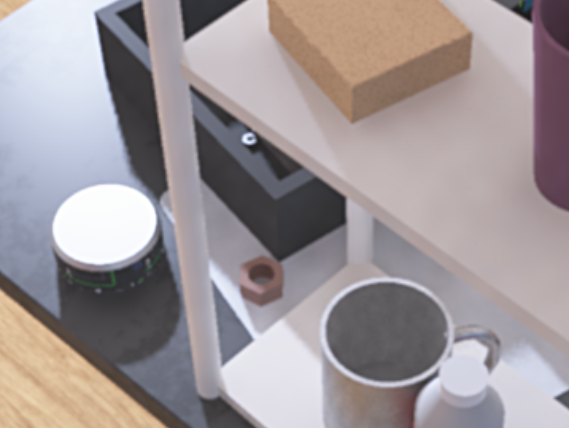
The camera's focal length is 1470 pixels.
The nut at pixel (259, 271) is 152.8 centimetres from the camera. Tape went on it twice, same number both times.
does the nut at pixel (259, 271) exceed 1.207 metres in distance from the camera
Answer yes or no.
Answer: Yes
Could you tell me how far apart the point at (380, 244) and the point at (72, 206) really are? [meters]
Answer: 0.327 metres
